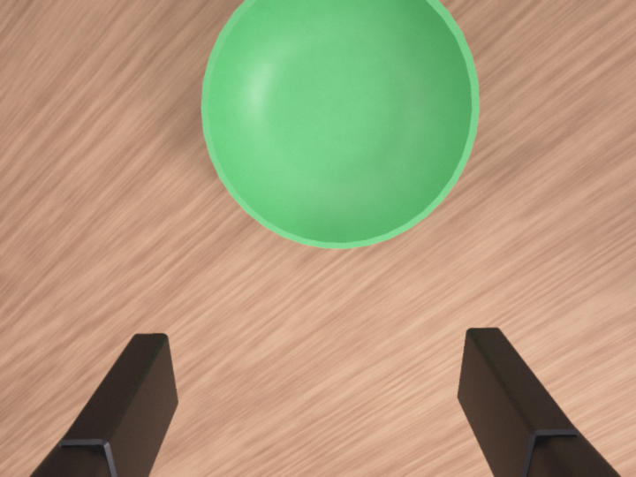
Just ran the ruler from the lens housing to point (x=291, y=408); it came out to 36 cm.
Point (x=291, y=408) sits 36 cm from the camera.
